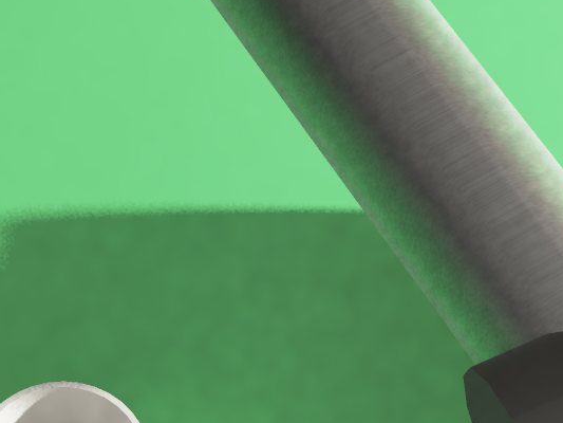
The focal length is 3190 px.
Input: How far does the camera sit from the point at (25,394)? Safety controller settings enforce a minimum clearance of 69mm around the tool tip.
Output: 1607mm.
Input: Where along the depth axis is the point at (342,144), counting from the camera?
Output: 1143mm.
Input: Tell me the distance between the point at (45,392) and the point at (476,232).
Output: 558mm.
